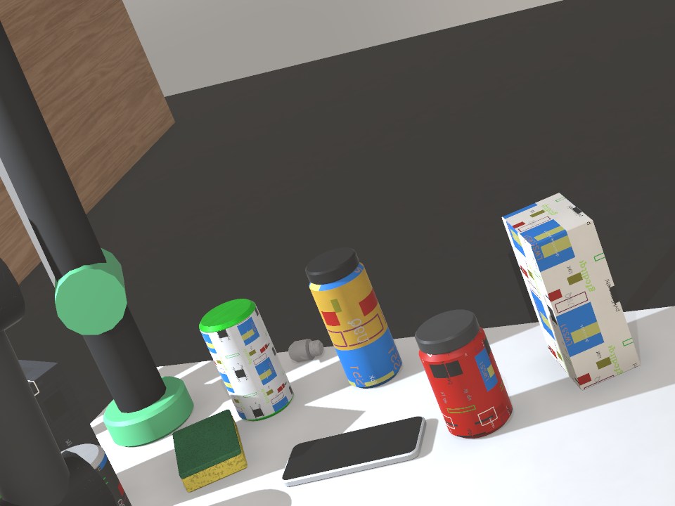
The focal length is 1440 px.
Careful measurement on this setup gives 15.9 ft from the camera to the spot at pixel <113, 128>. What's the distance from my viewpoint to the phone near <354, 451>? Around 3.8 ft
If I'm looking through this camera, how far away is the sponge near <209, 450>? Around 4 ft
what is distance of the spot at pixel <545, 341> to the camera Around 3.9 ft
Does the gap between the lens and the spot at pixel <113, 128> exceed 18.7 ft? No
